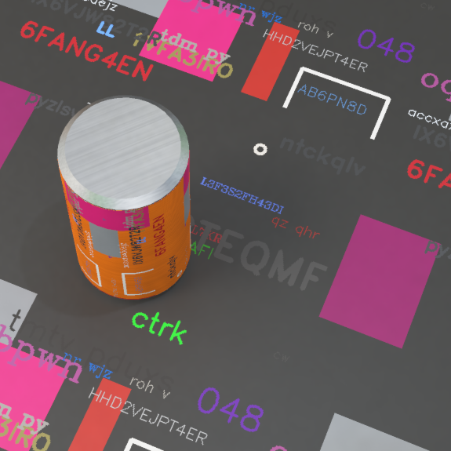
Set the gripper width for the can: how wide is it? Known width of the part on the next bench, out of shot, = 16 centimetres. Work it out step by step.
Depth ≈ 64.7 cm
Edge pixels: (65, 200), (189, 194)
Span in pixels = sqrt((189 - 65)^2 + (200 - 194)^2) = 124 px
Focal length ≈ 1270 px
True span = depth * span in pixels / focal length = 64.7 * 124 / 1270 = 6.3 cm
